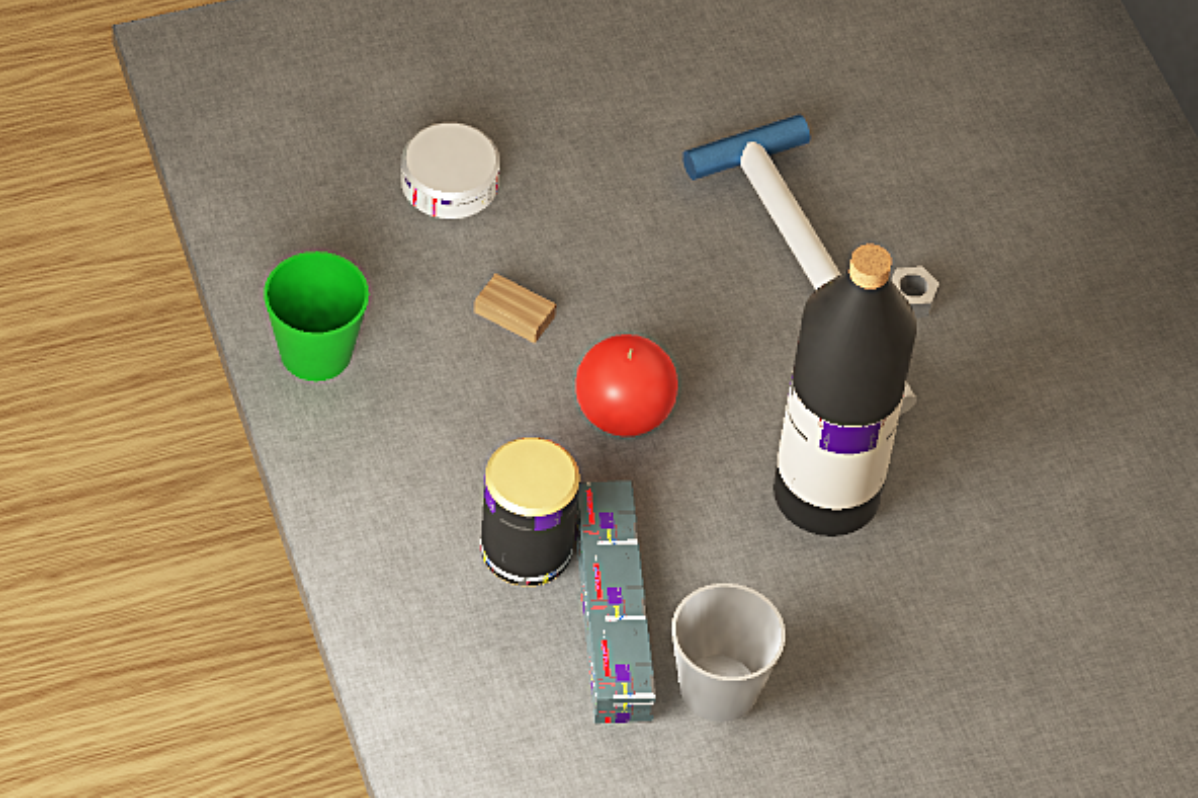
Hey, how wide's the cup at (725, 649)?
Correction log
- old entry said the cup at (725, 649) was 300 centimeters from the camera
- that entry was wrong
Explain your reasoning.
Depth ≈ 296.5 cm
Edge pixels: (676, 652), (780, 652)
Apparent span = 780 - 676 = 104 px
Focal length ≈ 3810 px
Real span = depth × apparent span / focal length = 296.5 × 104 / 3810 = 8.1 cm
